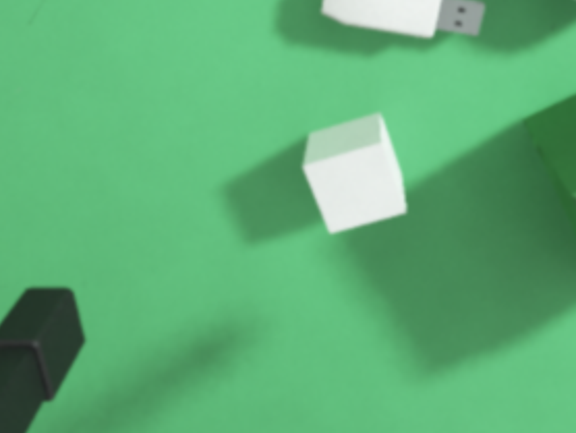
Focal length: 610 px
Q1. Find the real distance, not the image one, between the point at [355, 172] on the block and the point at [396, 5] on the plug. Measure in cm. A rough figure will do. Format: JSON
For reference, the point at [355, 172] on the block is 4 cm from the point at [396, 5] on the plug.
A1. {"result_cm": 4}

